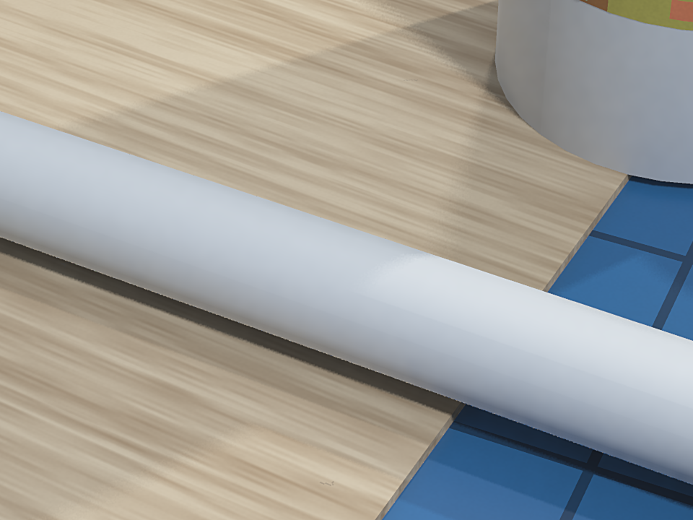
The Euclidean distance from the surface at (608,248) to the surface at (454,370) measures 6.8 centimeters.
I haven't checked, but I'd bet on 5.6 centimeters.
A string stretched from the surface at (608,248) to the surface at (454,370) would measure 6.8 centimeters.
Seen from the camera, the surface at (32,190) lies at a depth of 38.1 centimeters.
